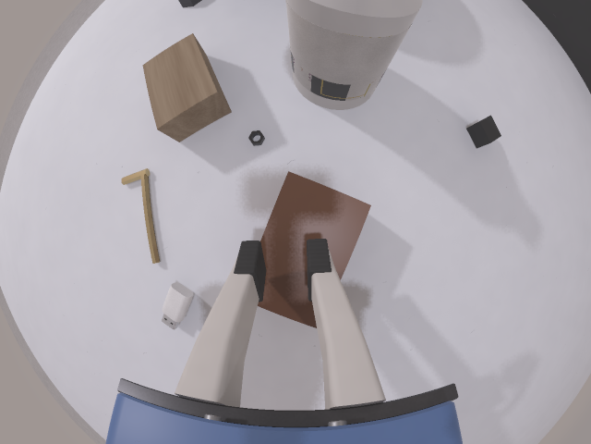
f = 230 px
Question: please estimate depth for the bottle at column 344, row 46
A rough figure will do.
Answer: Around 8 cm.

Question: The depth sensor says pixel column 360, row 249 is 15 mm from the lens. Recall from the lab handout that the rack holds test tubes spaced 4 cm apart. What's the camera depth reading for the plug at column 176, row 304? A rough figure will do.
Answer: Approximately 15 cm.

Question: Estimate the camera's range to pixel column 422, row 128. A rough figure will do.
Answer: About 15 cm.

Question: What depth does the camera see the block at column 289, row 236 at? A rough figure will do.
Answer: Somewhere near 13 cm.

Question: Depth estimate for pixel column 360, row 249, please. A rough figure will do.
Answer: I think there's been a mix-up: it looks like 15 cm, not 15 mm.

